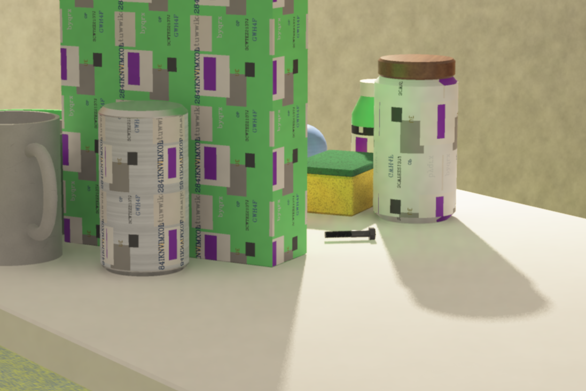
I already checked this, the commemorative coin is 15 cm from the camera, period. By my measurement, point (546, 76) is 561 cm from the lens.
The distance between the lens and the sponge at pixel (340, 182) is 153 cm.
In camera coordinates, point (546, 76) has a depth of 561 cm.
